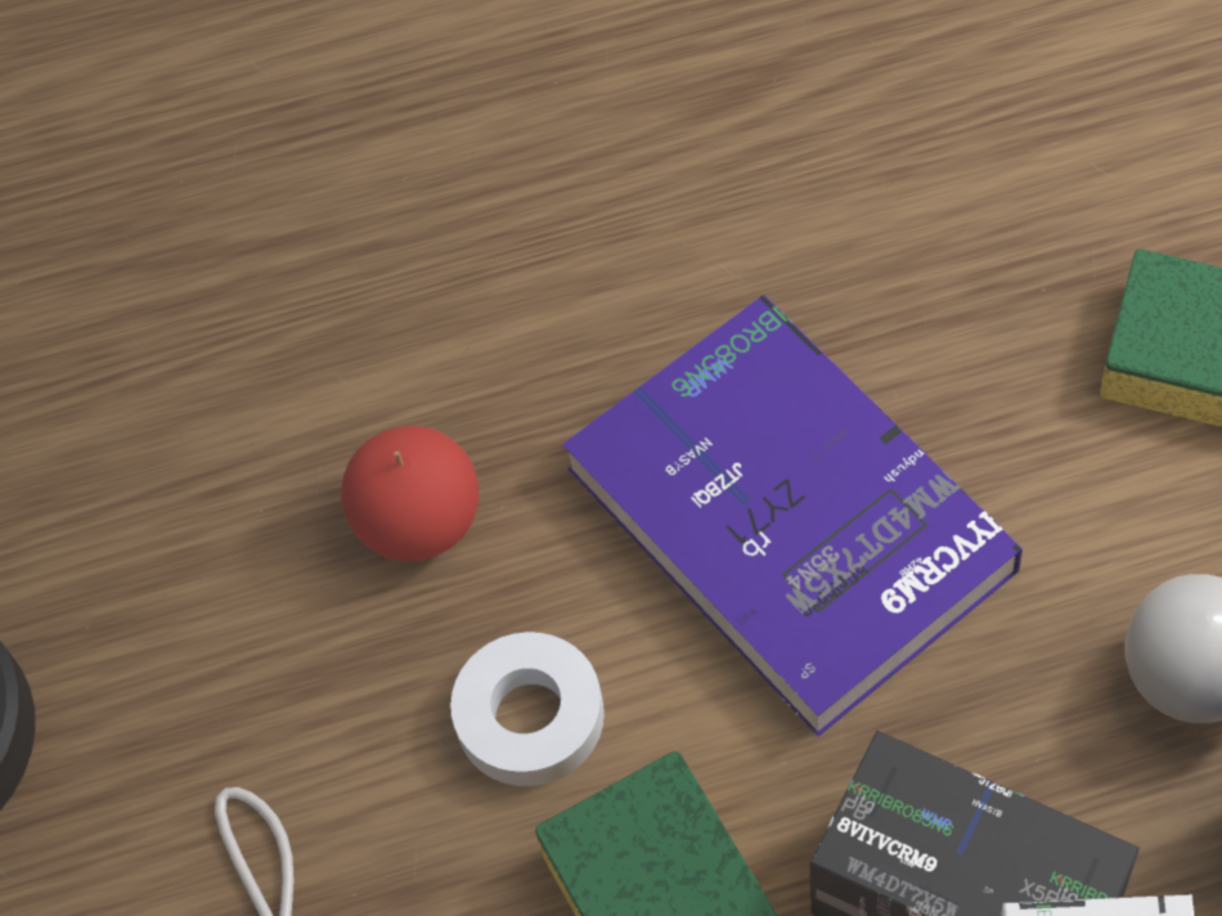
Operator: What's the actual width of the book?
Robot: 0.128 meters
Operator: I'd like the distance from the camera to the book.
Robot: 1.149 meters
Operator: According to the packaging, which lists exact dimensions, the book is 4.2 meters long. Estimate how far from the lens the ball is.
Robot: 1.075 meters
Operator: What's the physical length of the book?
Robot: 4.2 meters can't be right. It looks like about 0.186 meters.
